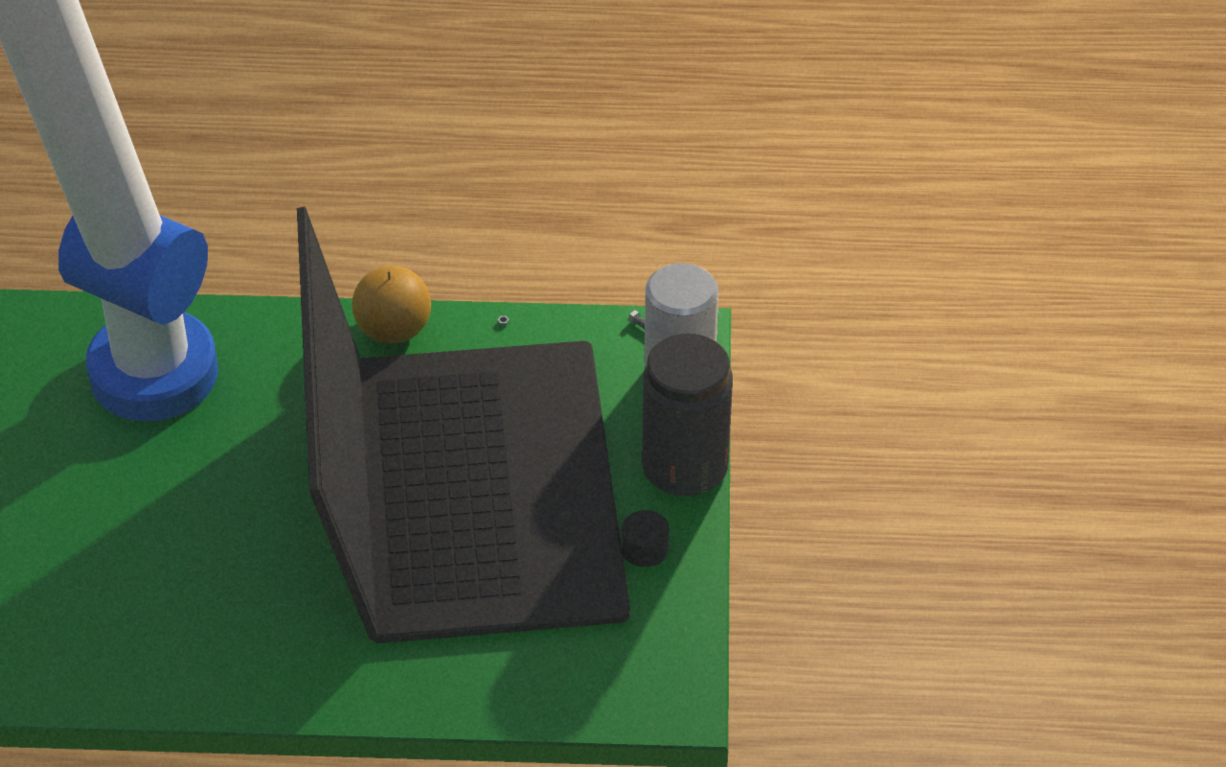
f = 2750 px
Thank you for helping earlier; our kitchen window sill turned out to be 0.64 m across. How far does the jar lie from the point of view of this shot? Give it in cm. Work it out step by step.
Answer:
True span ≈ 7.6 cm
Endpoints: (643, 413), (730, 415)
Span in pixels = sqrt((730 - 643)^2 + (415 - 413)^2) = 87 px
Distance from the camera = focal length * true span / span in pixels = 2750 * 7.6 / 87 = 240.2 cm
